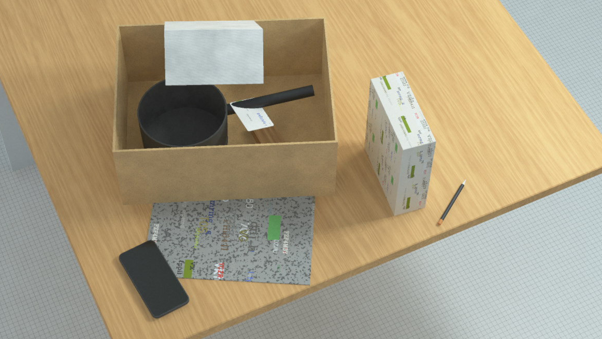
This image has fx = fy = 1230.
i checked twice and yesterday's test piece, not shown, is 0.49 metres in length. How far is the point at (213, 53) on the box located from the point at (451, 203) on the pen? 0.54 metres.
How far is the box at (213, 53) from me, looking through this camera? 2.14 metres.
